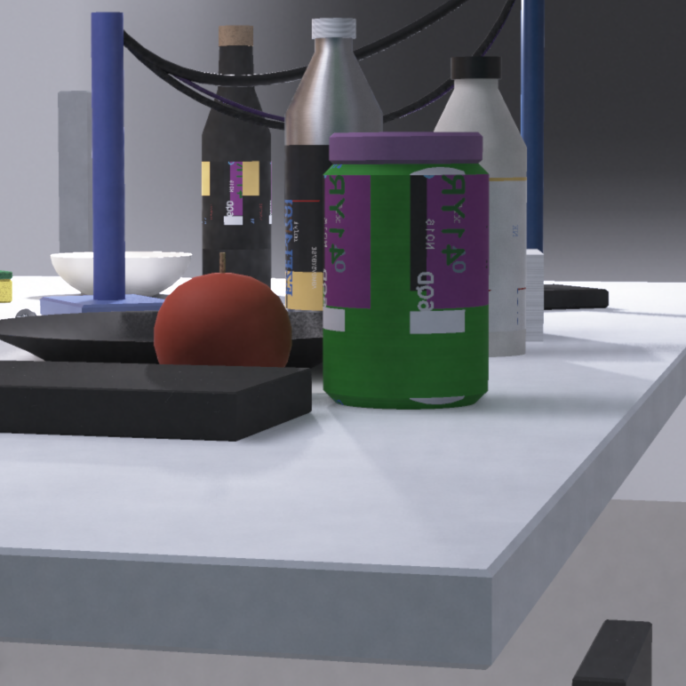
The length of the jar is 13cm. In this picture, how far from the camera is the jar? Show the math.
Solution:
True span ≈ 13.0 cm, as given
Edge pixels: (406, 131), (406, 409)
Apparent span = 409 - 131 = 278 px
Focal length ≈ 2300 px
Depth = focal length × true span / apparent span = 2300 × 13.0 / 278 = 107.6 cm
